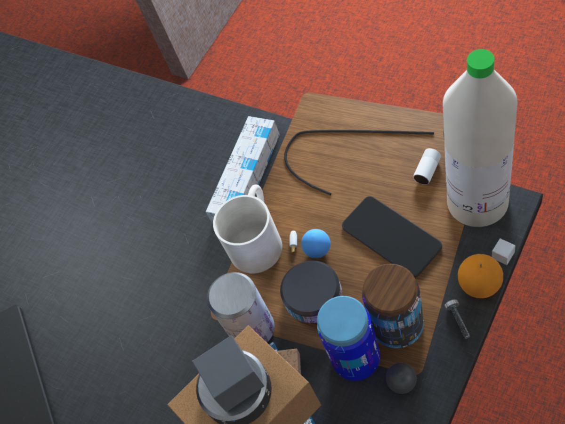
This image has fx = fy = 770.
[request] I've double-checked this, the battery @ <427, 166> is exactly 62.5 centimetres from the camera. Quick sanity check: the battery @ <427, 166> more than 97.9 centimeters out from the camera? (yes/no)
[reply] No.
